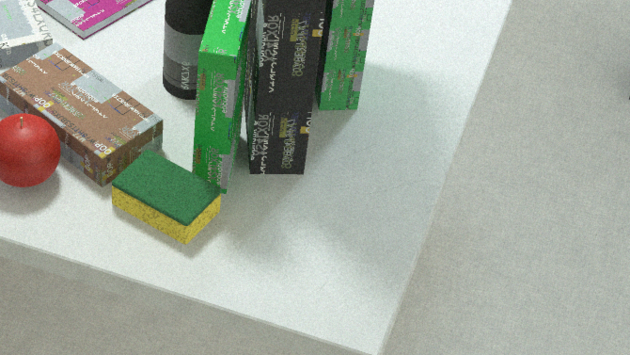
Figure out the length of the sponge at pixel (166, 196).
~0.1 m
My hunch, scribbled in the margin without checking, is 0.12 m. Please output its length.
~0.1 m
